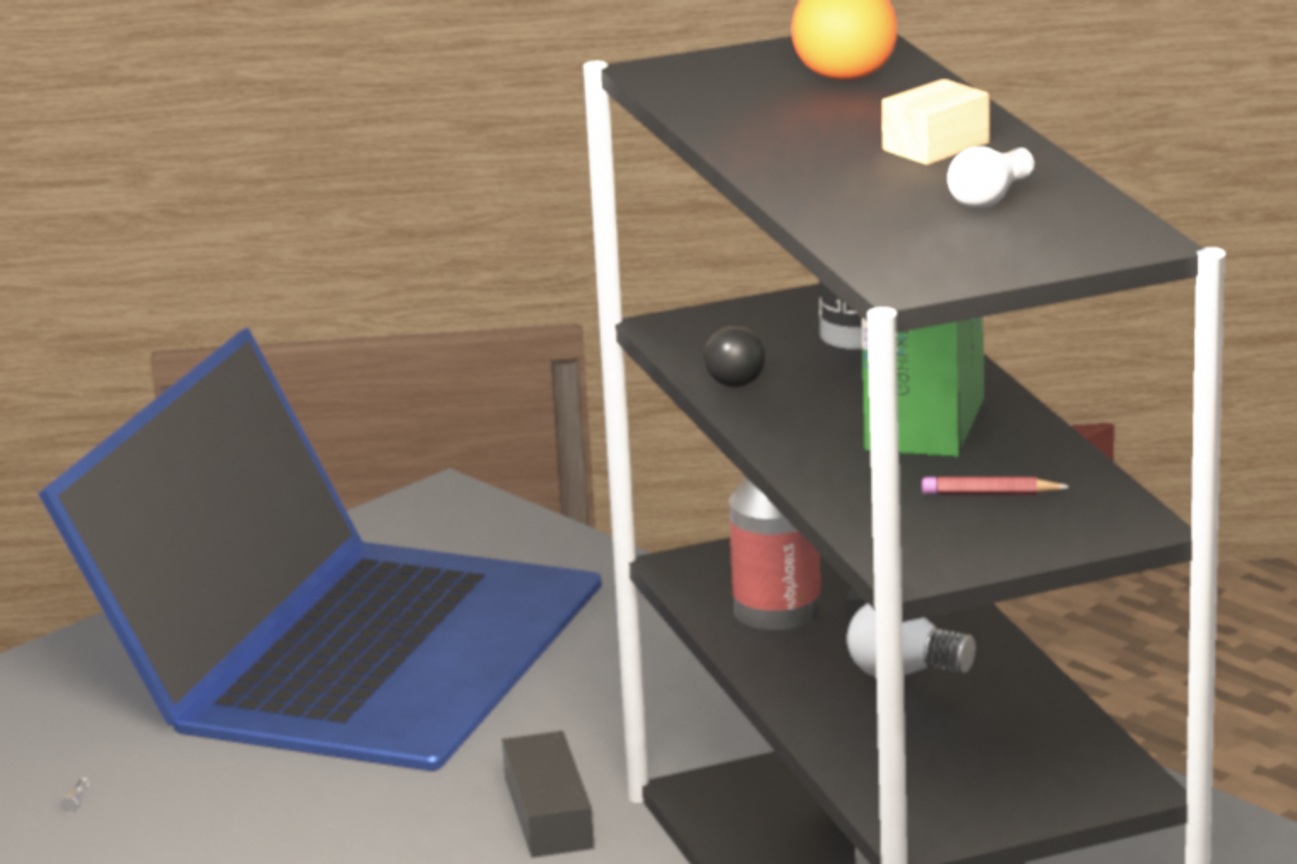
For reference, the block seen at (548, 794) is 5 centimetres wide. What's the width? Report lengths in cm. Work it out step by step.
True span = 5.0 cm (as stated)
So the width is 5.0 cm.
